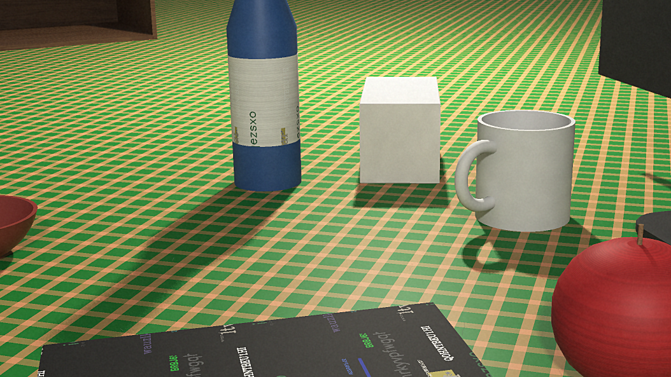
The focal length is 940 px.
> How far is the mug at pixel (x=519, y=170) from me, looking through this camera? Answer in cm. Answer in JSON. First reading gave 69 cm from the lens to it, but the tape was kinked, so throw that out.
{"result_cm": 69.2}
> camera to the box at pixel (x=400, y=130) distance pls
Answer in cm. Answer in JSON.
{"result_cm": 81.9}
